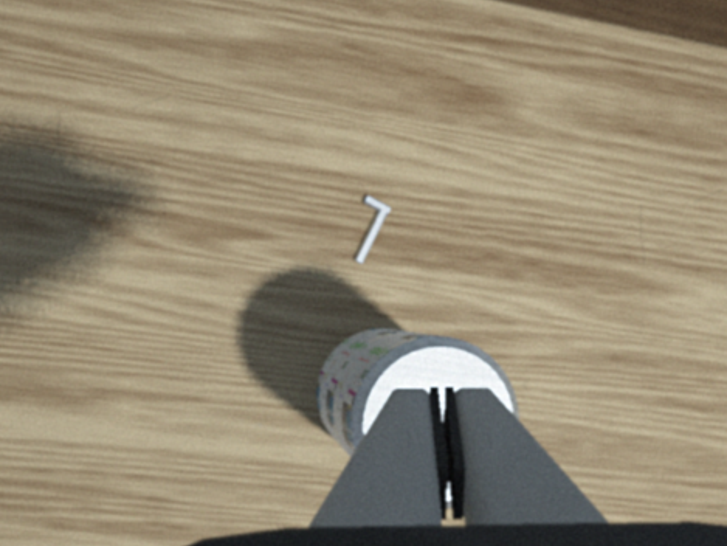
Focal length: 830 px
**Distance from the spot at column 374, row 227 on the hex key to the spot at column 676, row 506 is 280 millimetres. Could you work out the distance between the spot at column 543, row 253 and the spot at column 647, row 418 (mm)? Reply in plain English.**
It comes to 133 millimetres.

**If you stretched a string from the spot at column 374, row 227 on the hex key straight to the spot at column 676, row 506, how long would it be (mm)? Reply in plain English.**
Based on your figure, 280 millimetres.

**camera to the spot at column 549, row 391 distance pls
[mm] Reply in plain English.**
540 millimetres from the camera.

